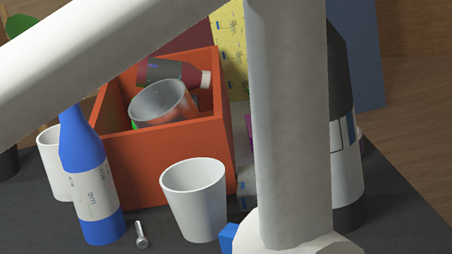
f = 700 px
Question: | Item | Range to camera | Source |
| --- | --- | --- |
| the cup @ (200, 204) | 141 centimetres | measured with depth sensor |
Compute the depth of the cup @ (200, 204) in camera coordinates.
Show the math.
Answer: Depth = 141.0 cm, as given
So the depth is 141.0 cm.
